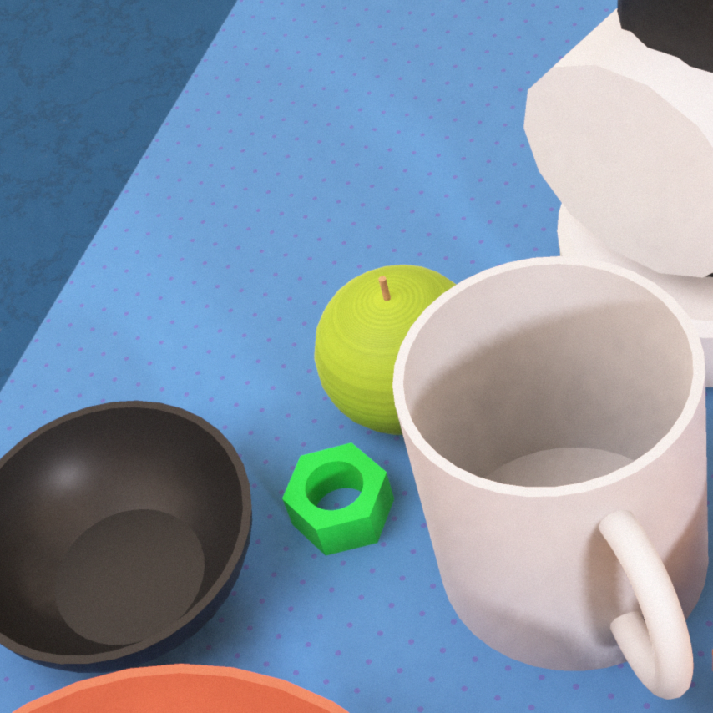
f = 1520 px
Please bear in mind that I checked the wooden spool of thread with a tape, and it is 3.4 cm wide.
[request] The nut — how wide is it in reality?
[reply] 3.6 cm
